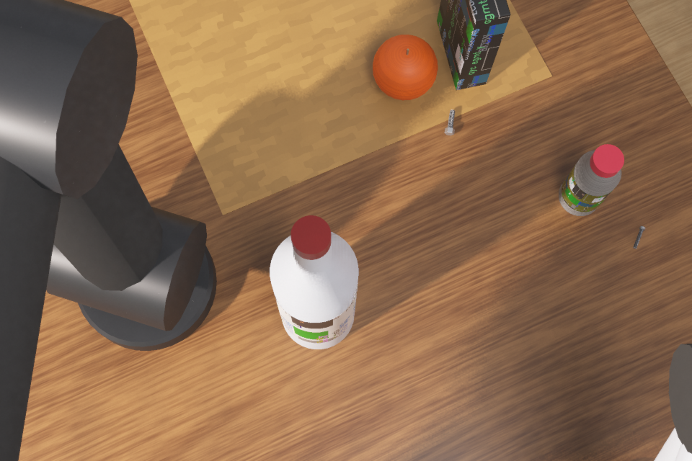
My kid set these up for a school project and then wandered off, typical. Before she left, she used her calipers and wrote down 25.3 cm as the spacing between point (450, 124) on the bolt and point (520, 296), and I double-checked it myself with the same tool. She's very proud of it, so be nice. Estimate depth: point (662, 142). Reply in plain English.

Depth: 132.1 cm.

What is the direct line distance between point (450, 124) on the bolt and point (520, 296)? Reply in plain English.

That's given as 25.3 cm.

